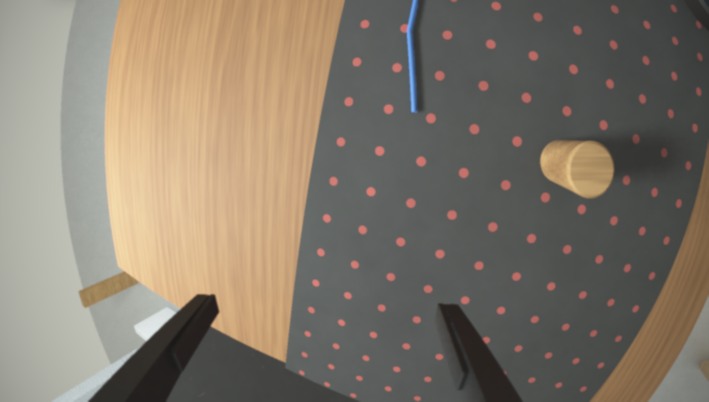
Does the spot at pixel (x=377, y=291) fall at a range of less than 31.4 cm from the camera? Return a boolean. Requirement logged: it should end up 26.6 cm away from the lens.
true
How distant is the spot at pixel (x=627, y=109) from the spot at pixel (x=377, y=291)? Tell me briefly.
Straight line: 23.9 cm.
